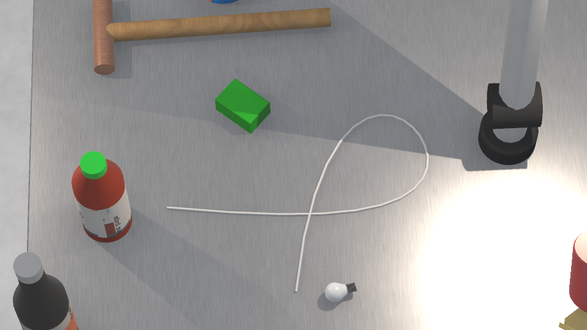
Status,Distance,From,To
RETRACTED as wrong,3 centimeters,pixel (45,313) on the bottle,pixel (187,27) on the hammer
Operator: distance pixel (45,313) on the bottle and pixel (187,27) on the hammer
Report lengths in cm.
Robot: Estimated: 49 centimeters.
